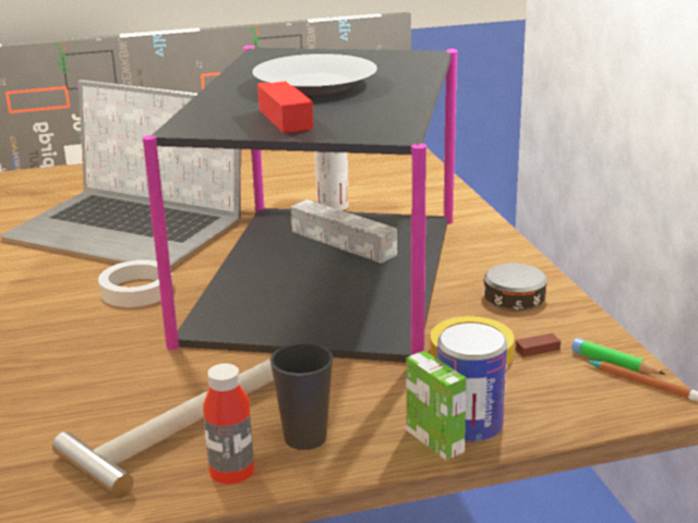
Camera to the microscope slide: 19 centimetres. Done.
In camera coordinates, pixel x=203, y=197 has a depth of 167 centimetres.
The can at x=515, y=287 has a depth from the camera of 135 centimetres.
